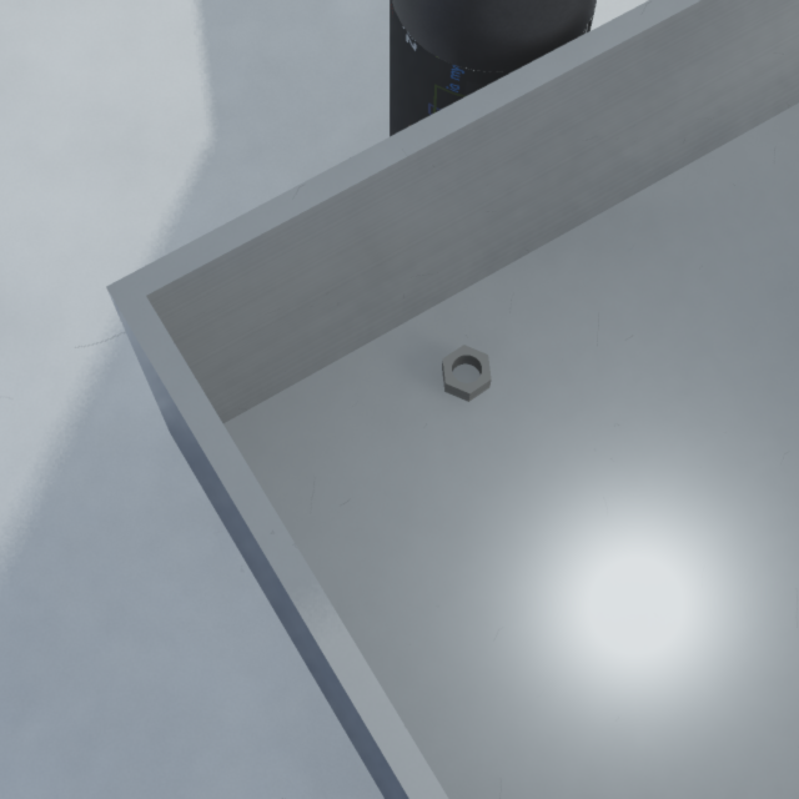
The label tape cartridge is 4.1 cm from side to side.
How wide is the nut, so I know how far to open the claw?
1.6 cm.
